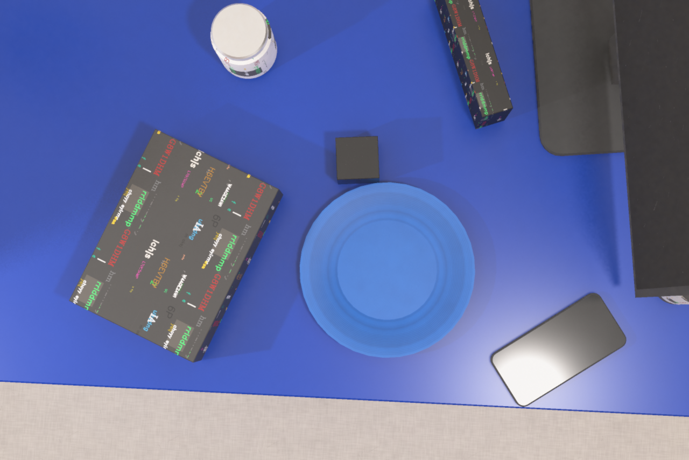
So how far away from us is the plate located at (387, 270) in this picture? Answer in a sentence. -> Along the camera's viewing axis, the plate located at (387, 270) is 4.5 ft out.
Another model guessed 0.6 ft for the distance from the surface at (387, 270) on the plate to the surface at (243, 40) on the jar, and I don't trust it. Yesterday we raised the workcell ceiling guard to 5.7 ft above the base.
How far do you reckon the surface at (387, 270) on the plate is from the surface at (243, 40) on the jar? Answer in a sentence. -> Between the surface at (387, 270) on the plate and the surface at (243, 40) on the jar, the distance is 1.1 ft.
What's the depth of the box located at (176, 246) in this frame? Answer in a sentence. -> Along the camera's viewing axis, the box located at (176, 246) is 4.4 ft out.
